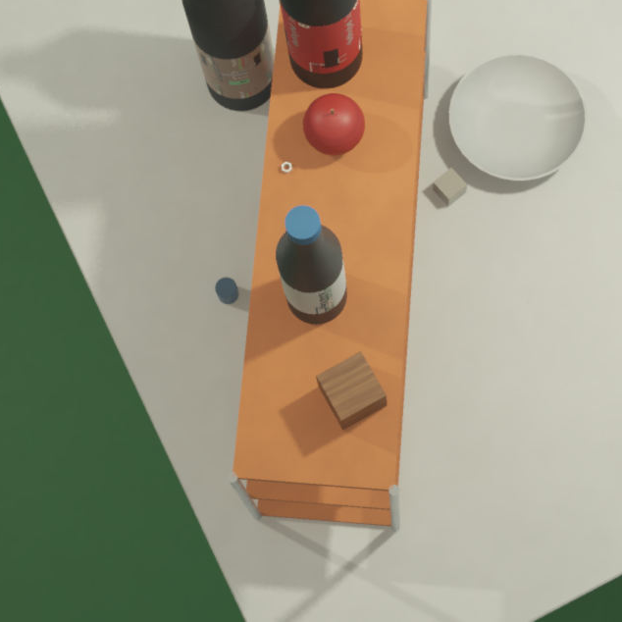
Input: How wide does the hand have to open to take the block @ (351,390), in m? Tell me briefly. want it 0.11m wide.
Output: Something like 0.05m.
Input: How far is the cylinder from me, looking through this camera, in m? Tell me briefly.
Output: Approximately 1.8m.
